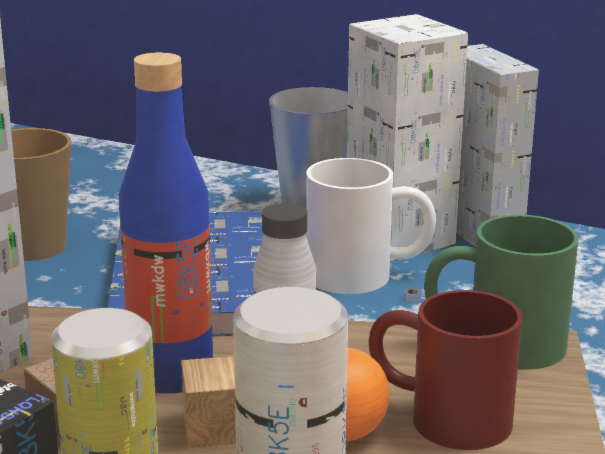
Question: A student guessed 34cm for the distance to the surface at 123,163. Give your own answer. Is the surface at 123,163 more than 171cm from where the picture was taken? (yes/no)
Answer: No

